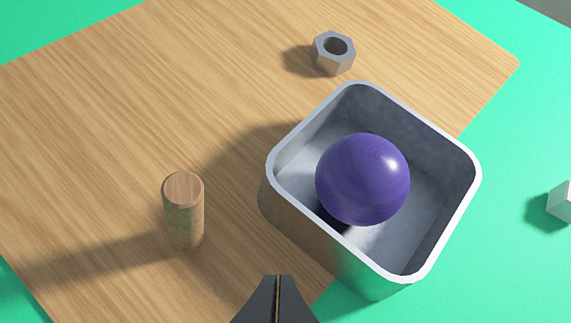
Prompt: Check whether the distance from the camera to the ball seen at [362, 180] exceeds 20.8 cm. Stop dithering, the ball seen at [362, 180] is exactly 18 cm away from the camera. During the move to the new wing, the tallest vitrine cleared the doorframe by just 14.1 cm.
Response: no

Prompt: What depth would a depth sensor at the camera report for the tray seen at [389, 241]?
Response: Along the camera's viewing axis, the tray seen at [389, 241] is 21.5 cm out.

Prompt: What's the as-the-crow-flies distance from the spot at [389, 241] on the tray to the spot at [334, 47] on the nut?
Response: As the crow flies, the spot at [389, 241] on the tray to the spot at [334, 47] on the nut is 14 cm.

